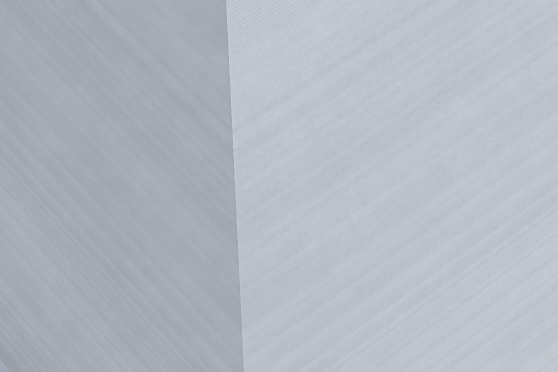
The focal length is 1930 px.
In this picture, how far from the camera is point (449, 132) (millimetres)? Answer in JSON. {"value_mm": 245}
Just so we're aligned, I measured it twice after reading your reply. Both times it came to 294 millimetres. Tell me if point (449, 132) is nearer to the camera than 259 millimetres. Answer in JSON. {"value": false}
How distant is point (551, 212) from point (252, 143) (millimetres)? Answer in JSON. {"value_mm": 101}
